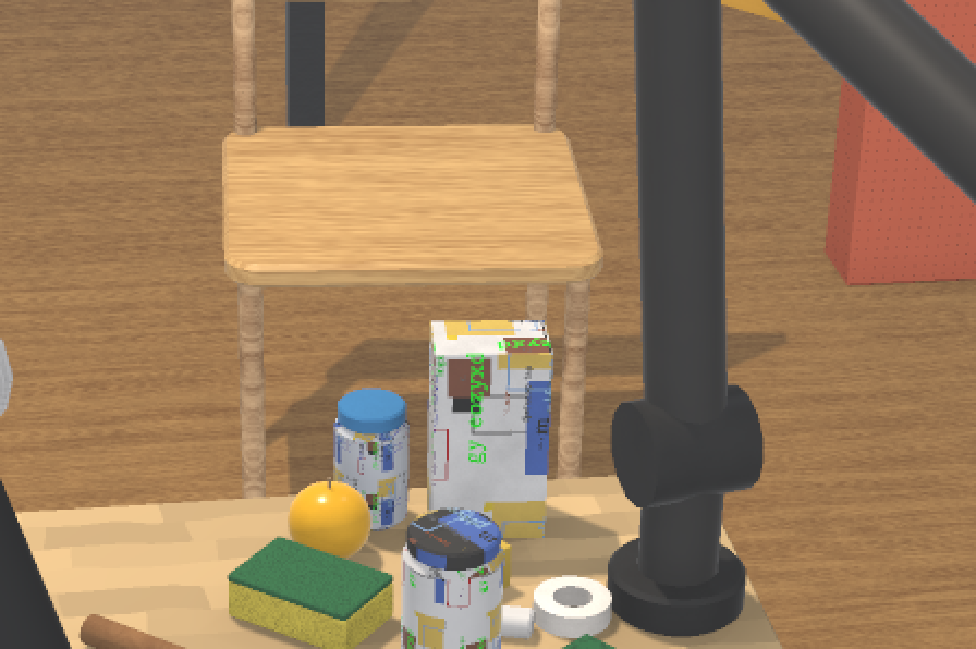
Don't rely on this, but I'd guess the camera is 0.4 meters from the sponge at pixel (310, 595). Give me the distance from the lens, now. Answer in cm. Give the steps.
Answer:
Real size ≈ 12.5 cm
Edges: (235, 570), (384, 620)
Apparent size = √((384 - 235)² + (620 - 570)²) = 157 px
Focal length ≈ 2710 px
Depth = focal length · real size / apparent size = 2710 · 12.5 / 157 = 215.8 cm
